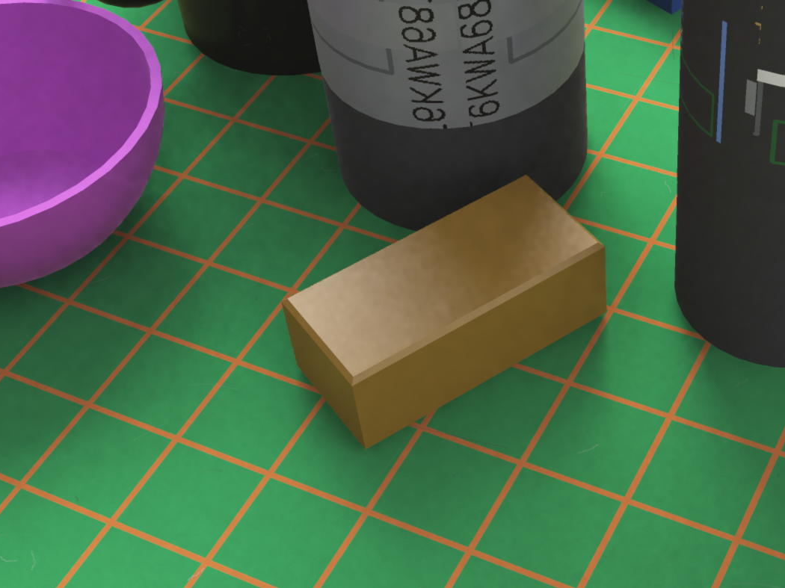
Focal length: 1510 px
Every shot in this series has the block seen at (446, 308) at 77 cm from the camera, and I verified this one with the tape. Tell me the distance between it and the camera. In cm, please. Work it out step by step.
Depth ≈ 77.0 cm (from the question)
So the depth is 77.0 cm.
